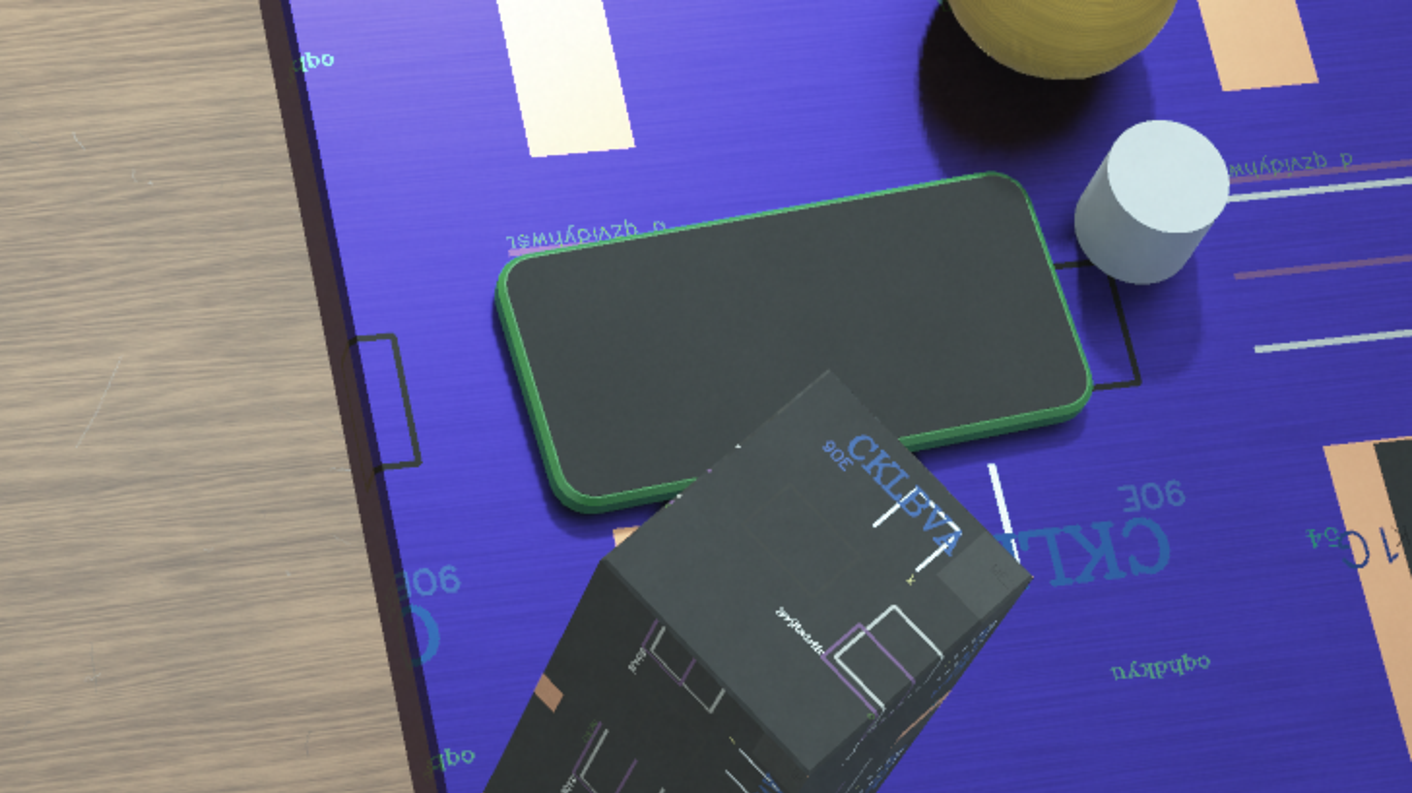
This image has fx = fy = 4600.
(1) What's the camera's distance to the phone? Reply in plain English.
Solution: The depth of the phone is 118.2 cm.
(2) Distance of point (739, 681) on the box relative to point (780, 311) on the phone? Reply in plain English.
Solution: Measured in 3D, the distance from point (780, 311) on the phone to point (739, 681) on the box is 25.5 cm.
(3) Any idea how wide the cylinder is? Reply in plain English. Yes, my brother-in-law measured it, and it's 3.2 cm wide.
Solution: The span of the cylinder from edge to edge is 3.2 cm.
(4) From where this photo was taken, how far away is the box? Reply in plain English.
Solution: In camera coordinates, the box has a depth of 95.6 cm.
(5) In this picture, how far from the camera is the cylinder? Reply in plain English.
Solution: The camera is separated from the cylinder by 120.7 cm.
